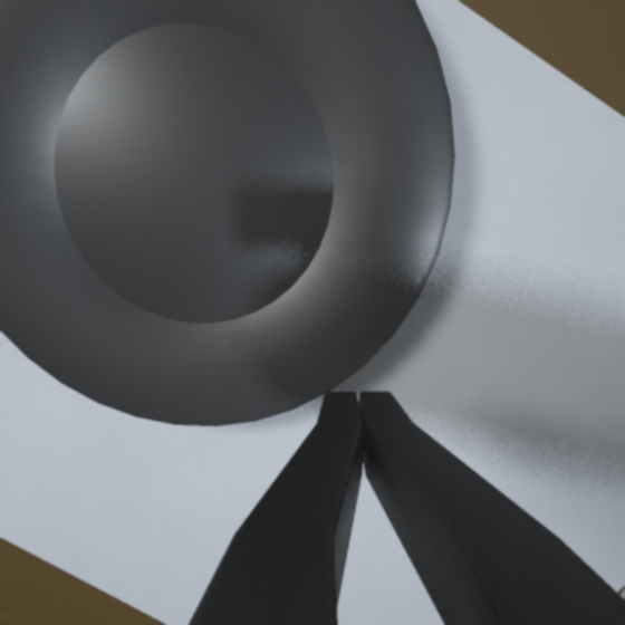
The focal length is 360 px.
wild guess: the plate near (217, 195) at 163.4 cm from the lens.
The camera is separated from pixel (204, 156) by 15.5 cm.
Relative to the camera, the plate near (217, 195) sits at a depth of 15.8 cm.
